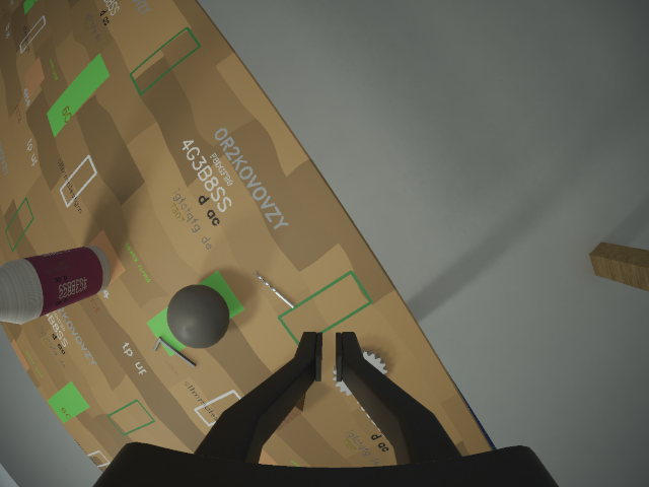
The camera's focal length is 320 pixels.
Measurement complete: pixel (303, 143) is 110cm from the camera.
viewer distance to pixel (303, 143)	110cm
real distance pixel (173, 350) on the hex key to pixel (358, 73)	110.7cm
